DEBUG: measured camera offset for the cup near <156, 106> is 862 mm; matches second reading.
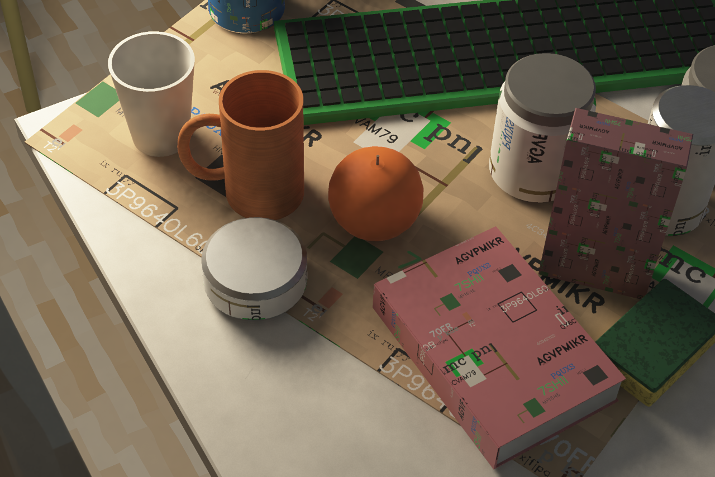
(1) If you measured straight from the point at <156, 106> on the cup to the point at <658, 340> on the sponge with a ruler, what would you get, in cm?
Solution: 34.5 cm
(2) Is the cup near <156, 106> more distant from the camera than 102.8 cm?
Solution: nope
